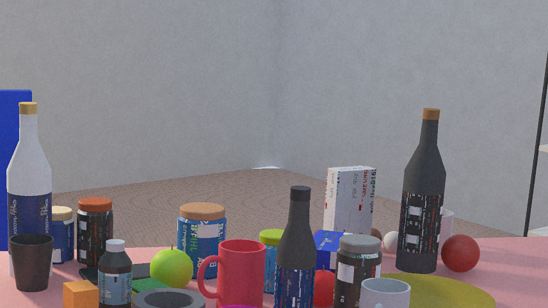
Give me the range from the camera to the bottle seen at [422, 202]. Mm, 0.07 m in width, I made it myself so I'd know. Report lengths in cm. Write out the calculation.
True size = 7.0 cm (from the question)
Endpoints: (403, 188), (444, 192)
Apparent size = √((444 − 403)² + (192 − 188)²) = 41 px
Focal length ≈ 970 px
Distance = focal length × true size / apparent size = 970 × 7.0 / 41 = 165.6 cm
